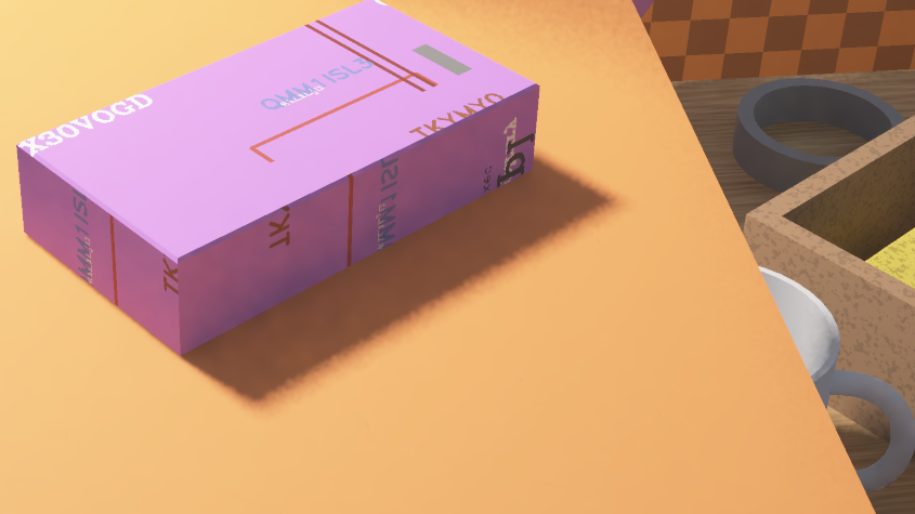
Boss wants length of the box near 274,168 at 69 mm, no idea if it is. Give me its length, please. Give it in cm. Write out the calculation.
Distance from the camera ≈ 43.5 cm
Edge pixels: (64, 263), (520, 75)
Size in the image = √((520 - 64)² + (263 - 75)²) = 493 px
Focal length ≈ 1760 px
Real size = distance from the camera · size in the image / focal length = 43.5 · 493 / 1760 = 12.2 cm
